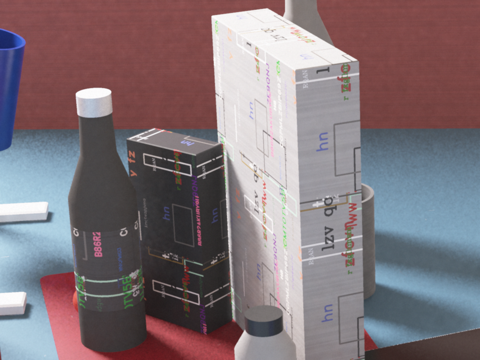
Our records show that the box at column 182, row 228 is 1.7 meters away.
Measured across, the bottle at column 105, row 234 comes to 0.08 meters.
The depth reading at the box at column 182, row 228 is 1.7 meters.
